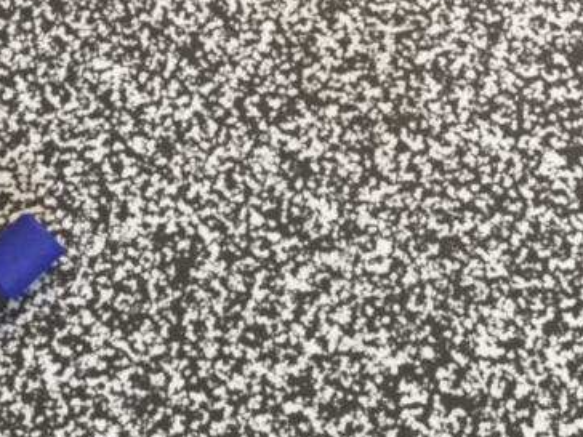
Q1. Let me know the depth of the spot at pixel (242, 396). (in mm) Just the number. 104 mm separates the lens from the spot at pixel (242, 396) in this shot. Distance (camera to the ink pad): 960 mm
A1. 104

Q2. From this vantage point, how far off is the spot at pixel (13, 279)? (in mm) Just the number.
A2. 100

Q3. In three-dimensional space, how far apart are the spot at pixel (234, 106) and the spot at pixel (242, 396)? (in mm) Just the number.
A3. 47

